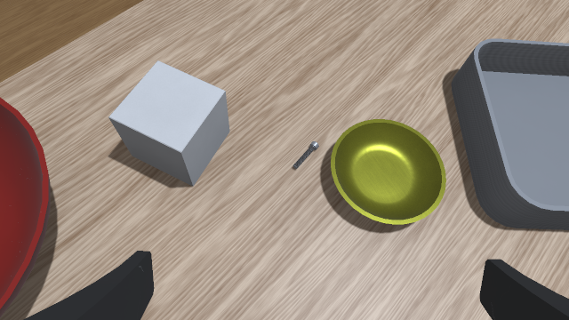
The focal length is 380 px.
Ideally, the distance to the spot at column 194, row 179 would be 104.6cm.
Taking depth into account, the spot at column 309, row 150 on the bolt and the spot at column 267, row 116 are 4.6cm apart.
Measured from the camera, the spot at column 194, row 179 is 26.1cm away.
